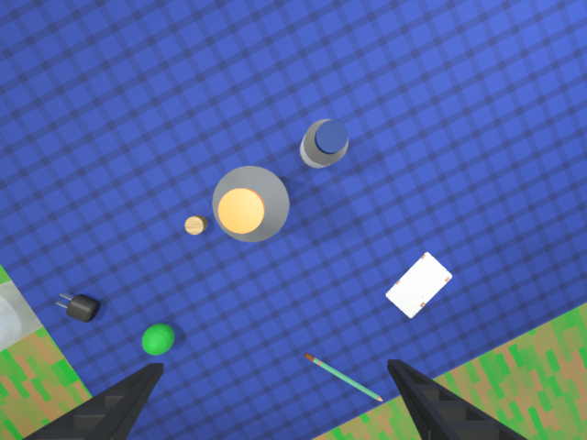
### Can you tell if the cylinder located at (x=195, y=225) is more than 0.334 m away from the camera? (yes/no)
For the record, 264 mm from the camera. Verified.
no

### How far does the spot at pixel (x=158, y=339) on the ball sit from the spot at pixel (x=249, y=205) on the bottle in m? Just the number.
0.204

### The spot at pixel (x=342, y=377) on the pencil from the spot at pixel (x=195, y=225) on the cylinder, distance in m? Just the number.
0.22

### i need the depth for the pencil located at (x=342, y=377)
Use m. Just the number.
0.3

